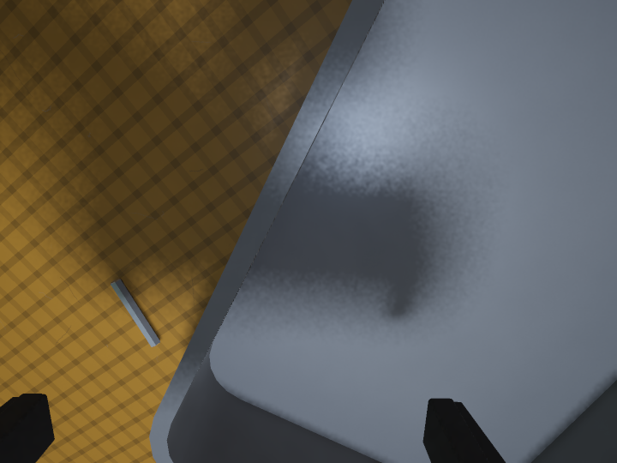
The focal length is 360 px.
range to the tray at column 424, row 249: 14.4 cm
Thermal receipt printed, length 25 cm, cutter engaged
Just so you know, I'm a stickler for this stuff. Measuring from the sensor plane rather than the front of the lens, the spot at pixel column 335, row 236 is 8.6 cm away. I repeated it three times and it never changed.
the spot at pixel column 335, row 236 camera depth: 8.6 cm
